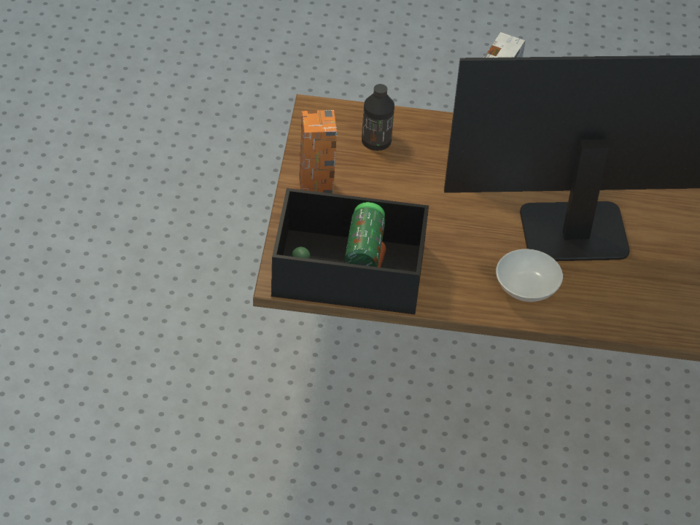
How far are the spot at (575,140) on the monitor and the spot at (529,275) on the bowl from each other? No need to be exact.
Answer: Approx. 1 foot
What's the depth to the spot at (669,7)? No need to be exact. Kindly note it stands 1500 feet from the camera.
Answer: 1500 feet can't be right. It looks like about 18 feet.
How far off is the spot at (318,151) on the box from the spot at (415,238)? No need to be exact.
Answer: Approx. 1 foot
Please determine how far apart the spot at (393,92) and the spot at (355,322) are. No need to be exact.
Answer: Approx. 3 feet
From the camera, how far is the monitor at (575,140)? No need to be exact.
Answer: Approx. 12 feet
